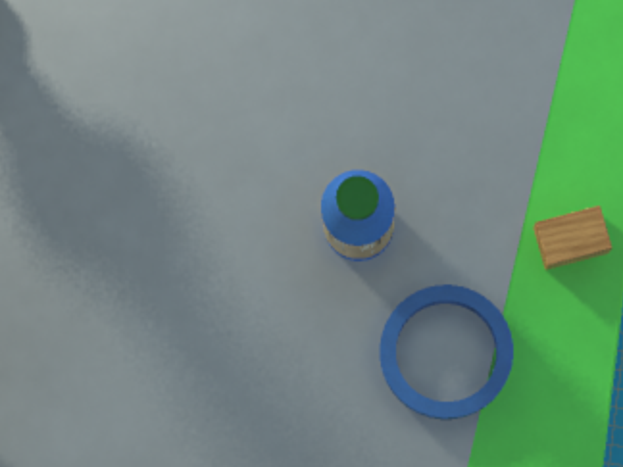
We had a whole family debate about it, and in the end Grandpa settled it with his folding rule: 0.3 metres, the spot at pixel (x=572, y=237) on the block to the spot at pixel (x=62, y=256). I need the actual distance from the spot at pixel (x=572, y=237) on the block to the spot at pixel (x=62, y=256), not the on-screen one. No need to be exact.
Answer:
0.3 metres
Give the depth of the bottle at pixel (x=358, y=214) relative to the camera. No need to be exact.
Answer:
Approx. 1.4 metres
